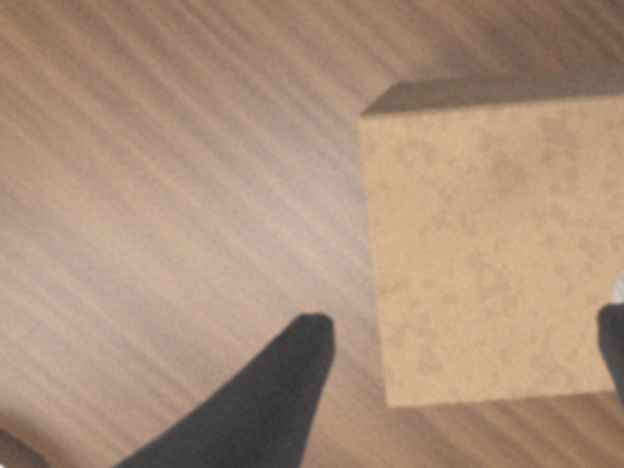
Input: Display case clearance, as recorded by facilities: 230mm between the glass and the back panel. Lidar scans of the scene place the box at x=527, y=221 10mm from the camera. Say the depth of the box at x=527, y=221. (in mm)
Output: That 10mm doesn't fit this picture. I'd estimate 161mm.
